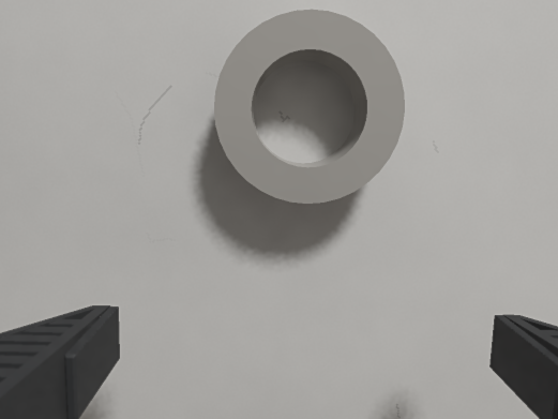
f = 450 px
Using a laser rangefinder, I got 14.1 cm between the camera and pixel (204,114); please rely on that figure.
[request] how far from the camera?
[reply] 14.1 cm
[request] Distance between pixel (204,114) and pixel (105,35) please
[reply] Around 3.9 cm
